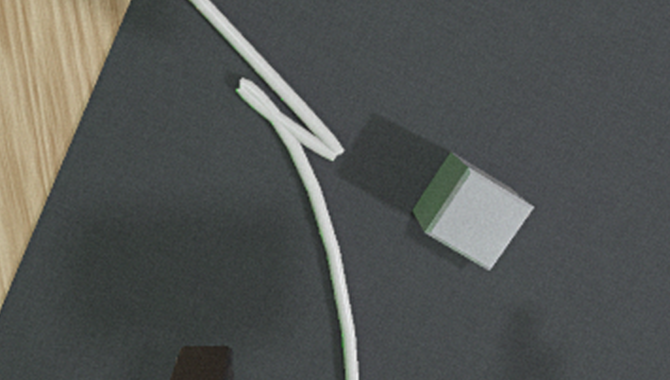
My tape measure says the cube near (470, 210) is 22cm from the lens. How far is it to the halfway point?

11cm

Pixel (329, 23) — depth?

22.6cm

